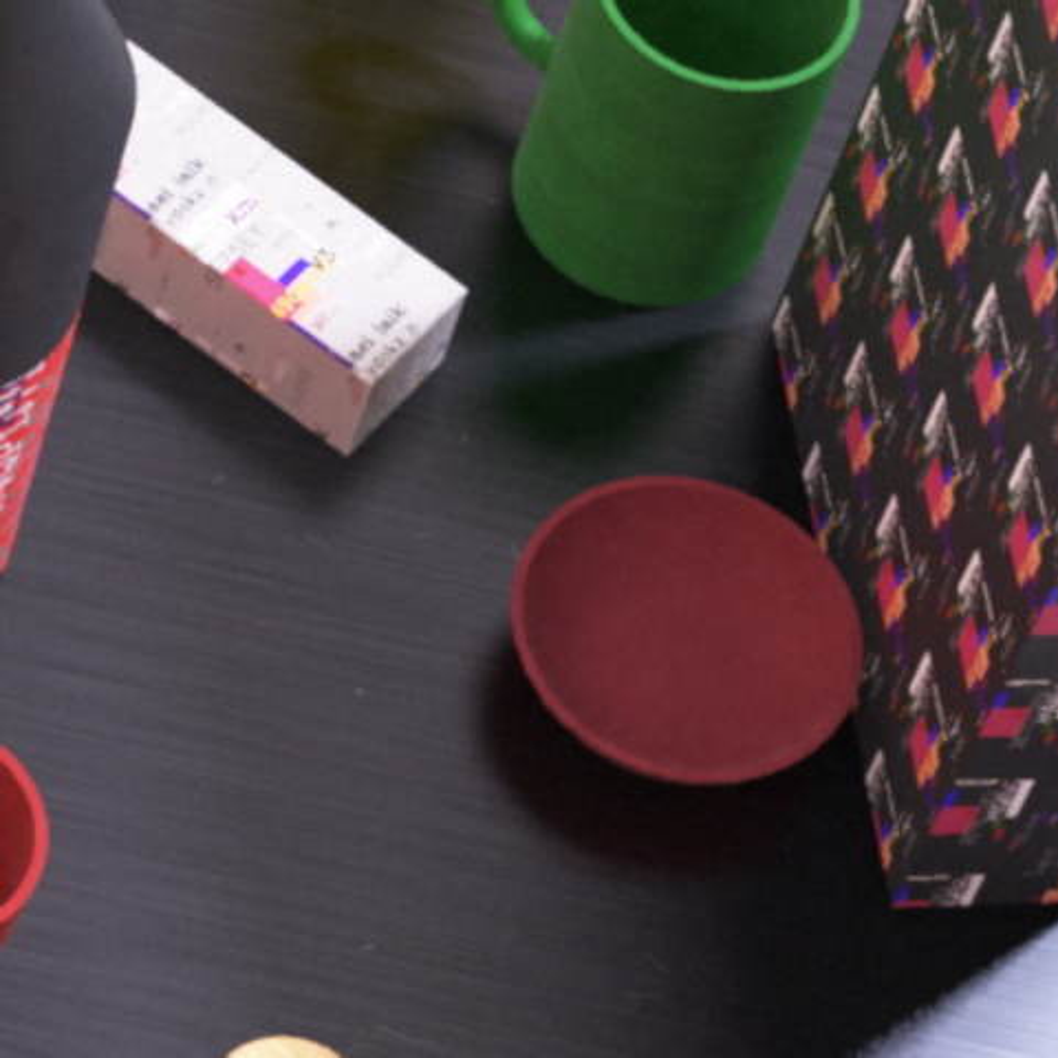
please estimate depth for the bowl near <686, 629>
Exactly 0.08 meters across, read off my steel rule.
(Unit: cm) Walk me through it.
Actual size: about 8.0 cm (as stated)
Edges: (514, 630), (860, 630)
Size in the image = 860 - 514 = 346 px
Focal length: about 7270 px
Distance from the camera = focal length * actual size / size in the image = 7270 * 8.0 / 346 = 168.1 cm
